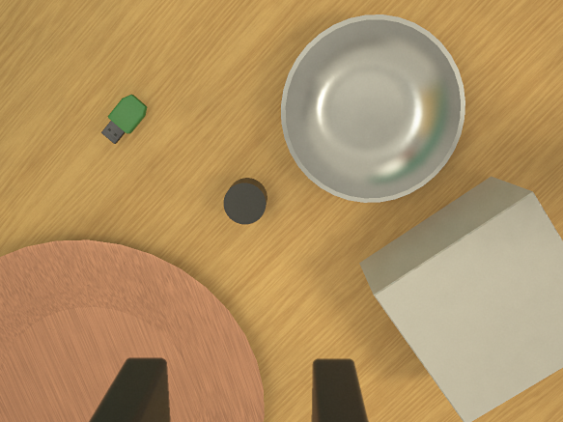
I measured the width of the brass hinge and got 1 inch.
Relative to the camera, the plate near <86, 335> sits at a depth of 16 inches.
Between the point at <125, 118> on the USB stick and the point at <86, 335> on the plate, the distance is 7 inches.
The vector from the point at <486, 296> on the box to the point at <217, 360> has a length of 8 inches.
